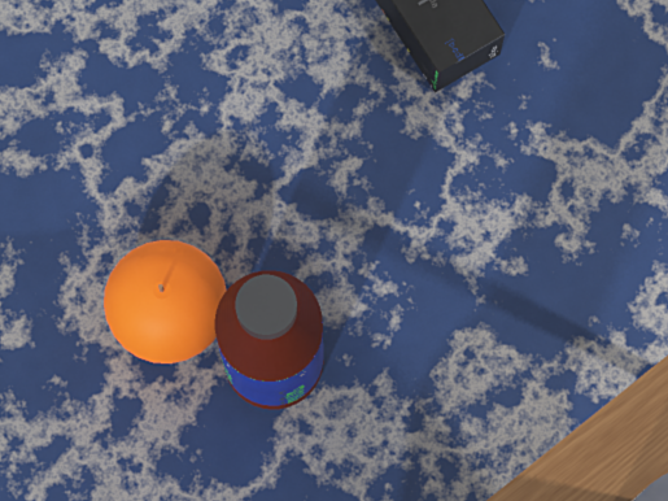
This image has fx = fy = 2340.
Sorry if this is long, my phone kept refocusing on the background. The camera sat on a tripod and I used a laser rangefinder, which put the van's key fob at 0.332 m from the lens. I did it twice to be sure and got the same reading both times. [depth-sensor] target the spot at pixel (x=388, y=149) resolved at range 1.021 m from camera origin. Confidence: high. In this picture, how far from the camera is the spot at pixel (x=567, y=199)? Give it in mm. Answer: 1016 mm
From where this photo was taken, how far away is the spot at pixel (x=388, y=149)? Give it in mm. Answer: 1021 mm
